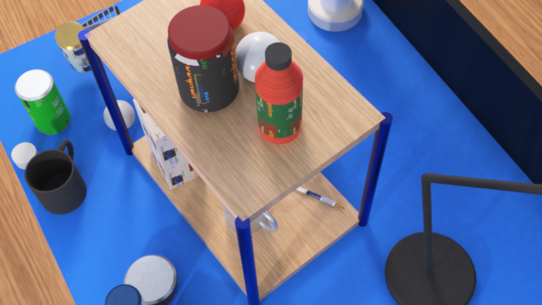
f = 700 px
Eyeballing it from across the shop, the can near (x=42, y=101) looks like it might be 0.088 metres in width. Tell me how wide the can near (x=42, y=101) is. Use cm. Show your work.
Depth ≈ 123.0 cm
Endpoints: (26, 110), (60, 93)
Size in the image = √((60 − 26)² + (110 − 93)²) = 38 px
True size = depth × size in the image / focal length = 123.0 × 38 / 700 = 6.7 cm
